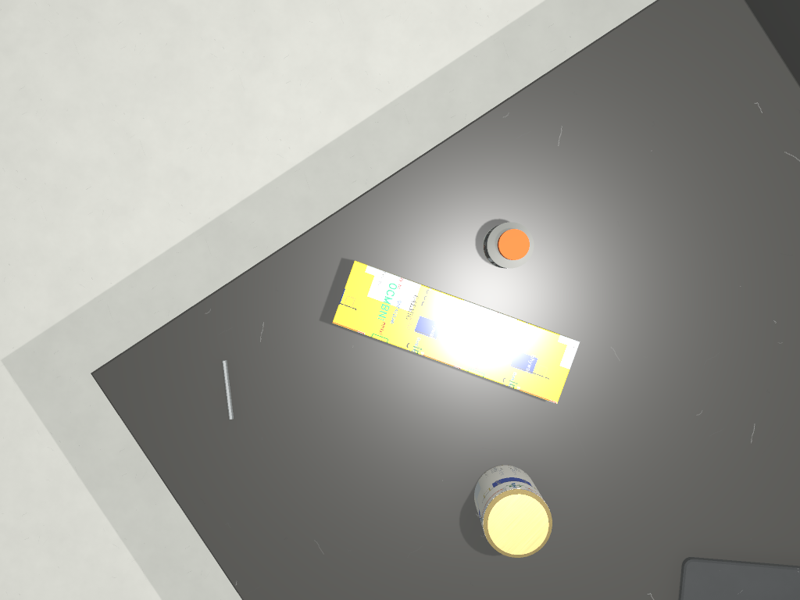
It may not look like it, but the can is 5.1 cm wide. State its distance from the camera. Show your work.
True span = 5.1 cm (as stated)
Opposite edges: (483, 528), (540, 494)
Span in pixels = √((540 − 483)² + (528 − 494)²) = 66 px
Focal length ≈ 1000 px
Distance from the camera = focal length × true span ÷ span in pixels = 1000 × 5.1 ÷ 66 = 77.3 cm
